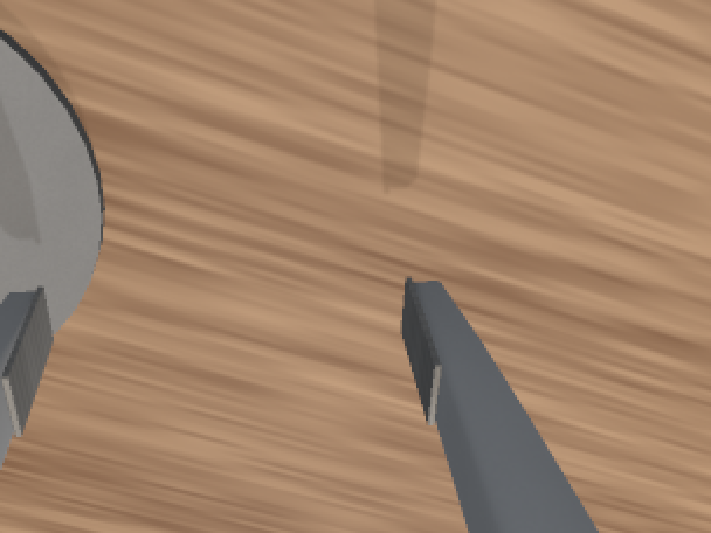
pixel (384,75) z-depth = 5.7 inches
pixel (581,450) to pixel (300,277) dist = 3.5 inches
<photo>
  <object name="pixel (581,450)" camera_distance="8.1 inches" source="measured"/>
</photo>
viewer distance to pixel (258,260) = 6.4 inches
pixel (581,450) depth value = 8.1 inches
